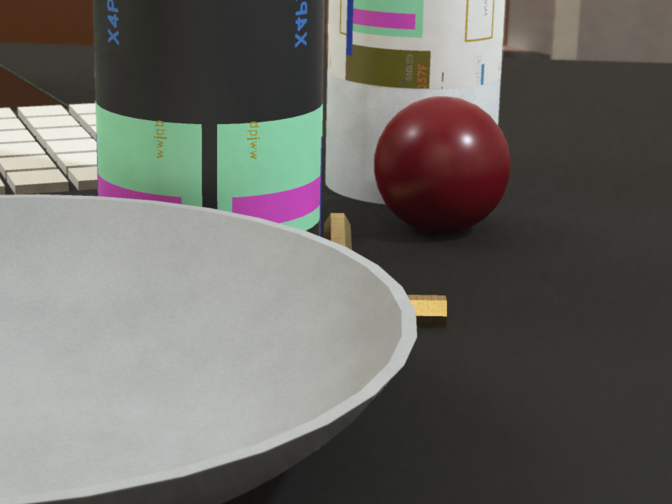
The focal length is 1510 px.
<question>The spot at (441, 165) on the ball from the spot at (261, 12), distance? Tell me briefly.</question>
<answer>approx 9.2cm</answer>
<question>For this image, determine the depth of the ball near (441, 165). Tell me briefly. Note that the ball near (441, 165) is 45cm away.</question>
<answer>The depth is 45cm.</answer>
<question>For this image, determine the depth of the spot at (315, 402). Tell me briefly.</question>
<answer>Depth: 30.7cm.</answer>
